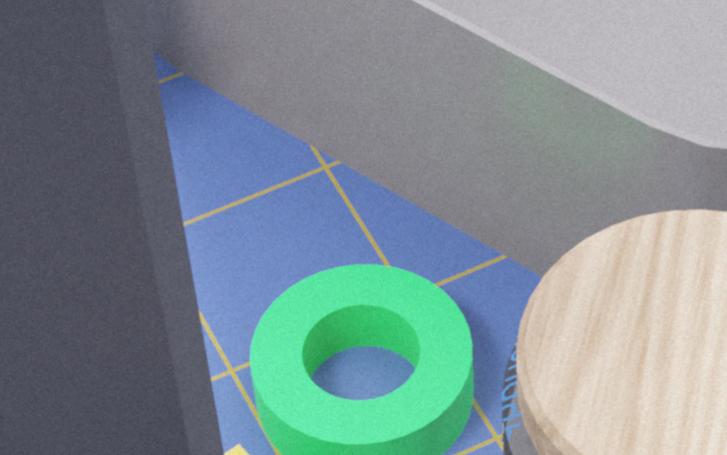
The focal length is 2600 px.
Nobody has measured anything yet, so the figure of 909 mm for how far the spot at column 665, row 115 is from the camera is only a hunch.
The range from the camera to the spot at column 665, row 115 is 767 mm.
